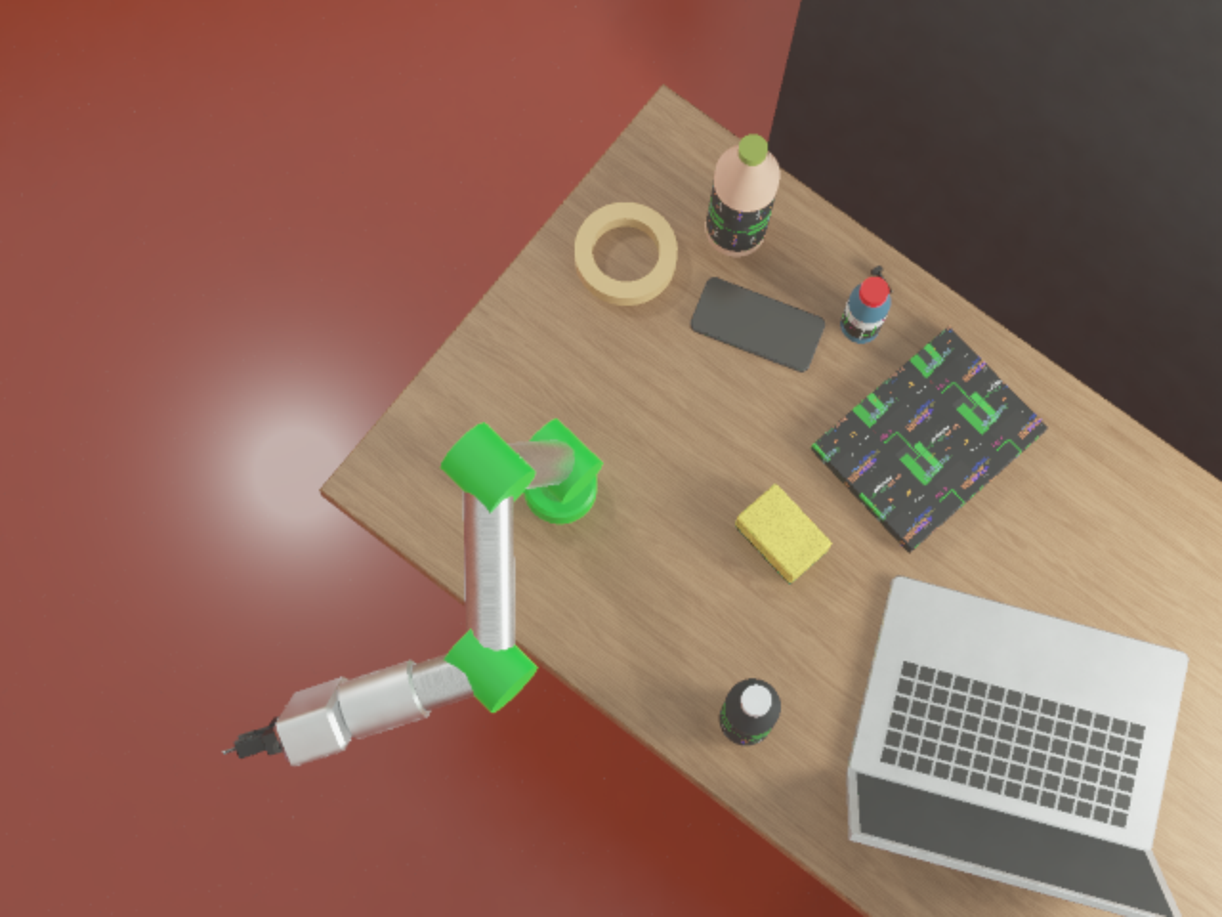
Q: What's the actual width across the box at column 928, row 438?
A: 0.21 meters
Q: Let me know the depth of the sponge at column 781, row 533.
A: 2.22 meters
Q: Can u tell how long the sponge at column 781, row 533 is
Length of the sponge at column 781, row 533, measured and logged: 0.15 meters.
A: 0.15 meters
